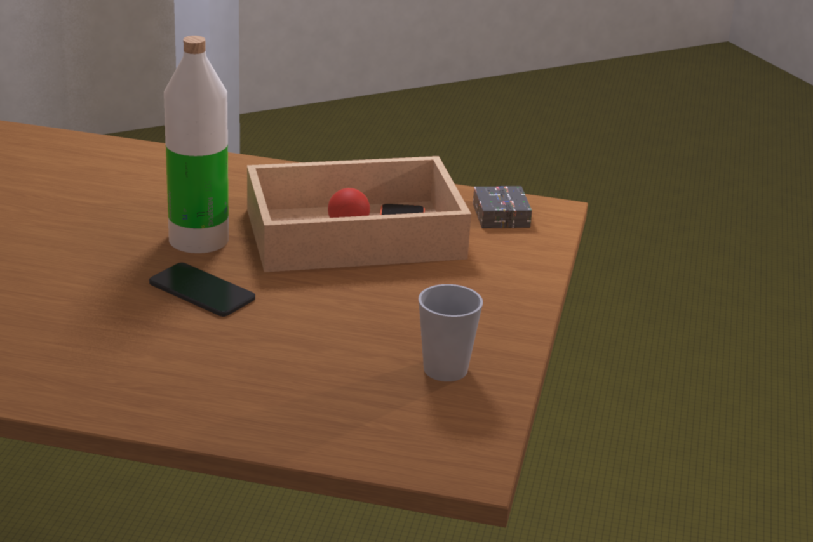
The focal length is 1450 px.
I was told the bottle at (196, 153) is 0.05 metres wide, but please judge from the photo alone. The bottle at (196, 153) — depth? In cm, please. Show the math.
Real span ≈ 8.6 cm
Opposite edges: (165, 144), (227, 143)
Span in the image = √((227 - 165)² + (144 - 143)²) = 62 px
Depth = focal length × real span / span in the image = 1450 × 8.6 / 62 = 201.1 cm
